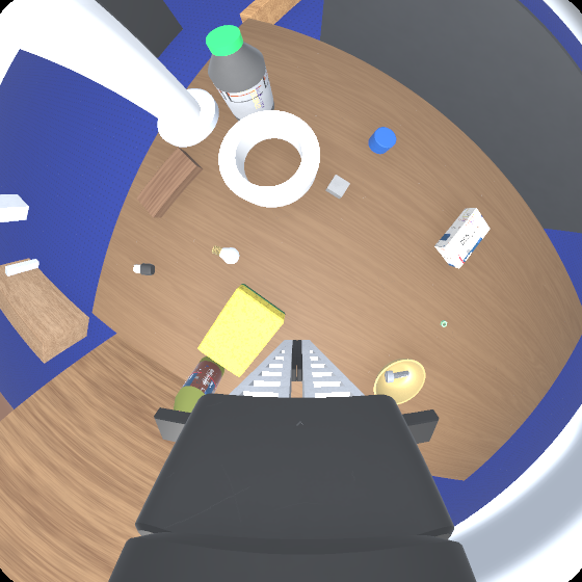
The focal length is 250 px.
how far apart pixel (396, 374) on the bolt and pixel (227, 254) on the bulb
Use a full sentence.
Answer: Taking depth into account, pixel (396, 374) on the bolt and pixel (227, 254) on the bulb are 30.2 cm apart.
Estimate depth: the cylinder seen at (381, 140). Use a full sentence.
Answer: The distance from the camera to the cylinder seen at (381, 140) is 25.3 cm.
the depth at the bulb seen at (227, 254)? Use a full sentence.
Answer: The distance between the lens and the bulb seen at (227, 254) is 30.7 cm.
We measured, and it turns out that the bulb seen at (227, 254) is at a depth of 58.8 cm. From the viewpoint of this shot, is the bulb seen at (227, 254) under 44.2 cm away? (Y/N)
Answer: N
